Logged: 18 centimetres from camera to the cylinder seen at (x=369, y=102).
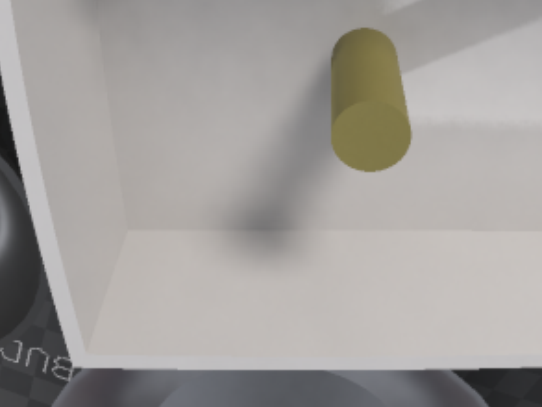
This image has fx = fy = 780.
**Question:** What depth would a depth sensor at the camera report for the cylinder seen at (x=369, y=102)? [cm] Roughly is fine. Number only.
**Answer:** 18

